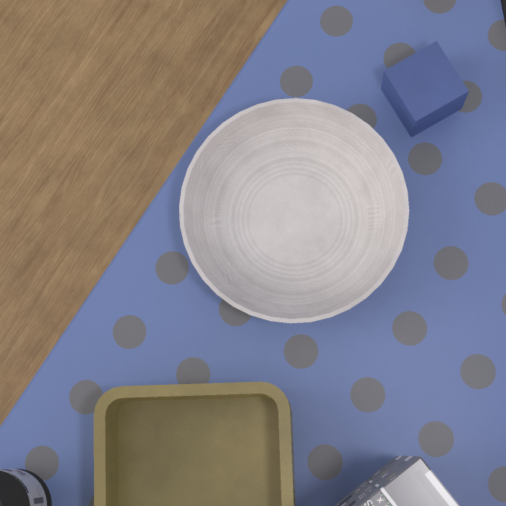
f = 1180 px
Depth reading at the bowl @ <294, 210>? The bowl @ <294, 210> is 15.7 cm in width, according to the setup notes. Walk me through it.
Actual size = 15.7 cm (your figure)
Edges: (179, 210), (408, 210)
Size in the image = 408 - 179 = 229 px
Distance = focal length * actual size / size in the image = 1180 * 15.7 / 229 = 80.9 cm
